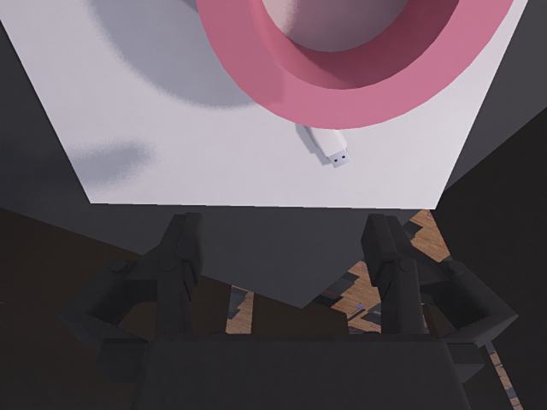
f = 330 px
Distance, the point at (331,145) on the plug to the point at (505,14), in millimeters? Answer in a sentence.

The point at (331,145) on the plug and the point at (505,14) are 103 millimetres apart.

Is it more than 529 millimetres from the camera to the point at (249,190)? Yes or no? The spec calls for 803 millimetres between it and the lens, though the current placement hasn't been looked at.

no

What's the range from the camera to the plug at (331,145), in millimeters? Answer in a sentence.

The distance between the lens and the plug at (331,145) is 206 millimetres.

